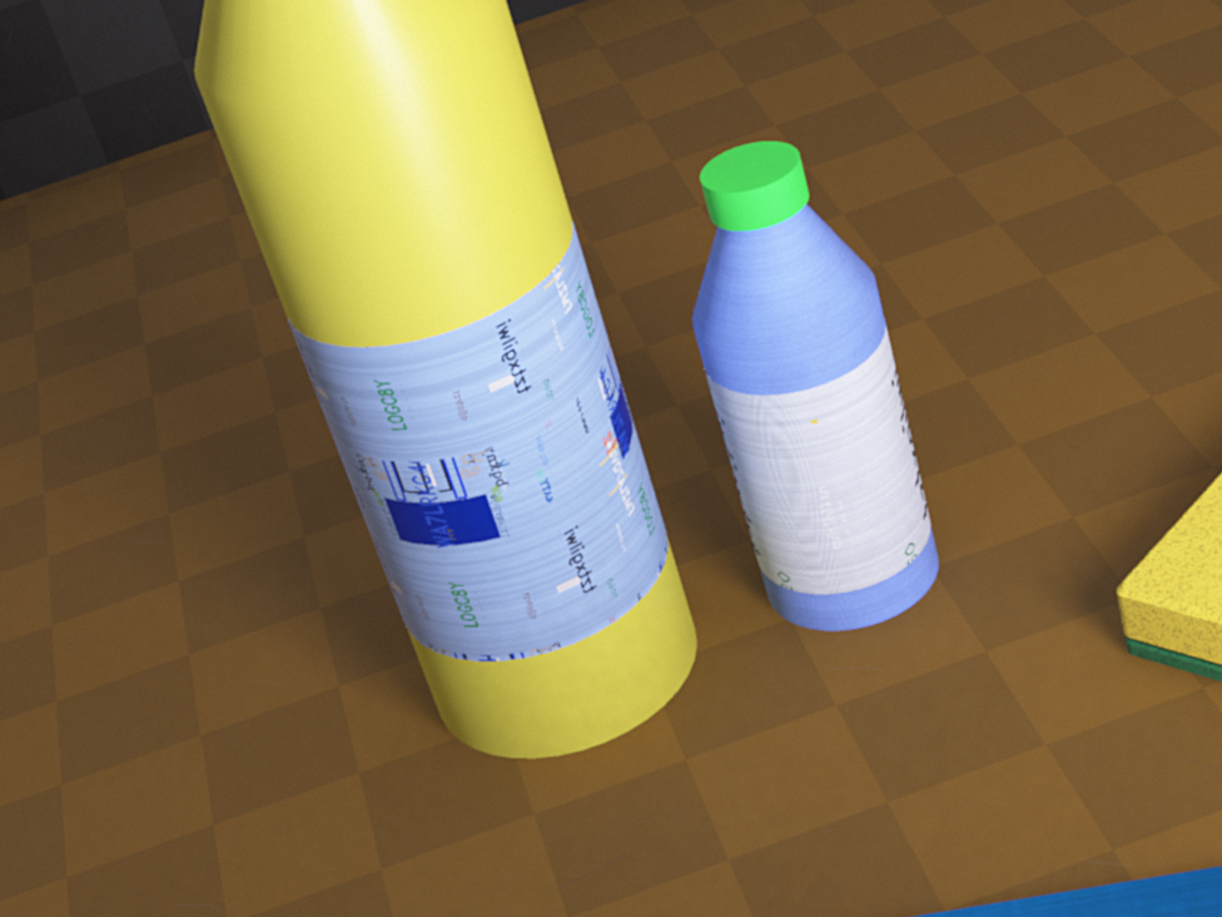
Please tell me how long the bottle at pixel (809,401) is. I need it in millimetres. My estimate is 159 mm.
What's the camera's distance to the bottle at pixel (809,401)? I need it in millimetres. Approximately 725 mm.
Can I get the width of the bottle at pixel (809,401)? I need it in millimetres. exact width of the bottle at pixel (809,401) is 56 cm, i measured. I think there's been a mix-up: it looks like 56 mm, not 56 cm.
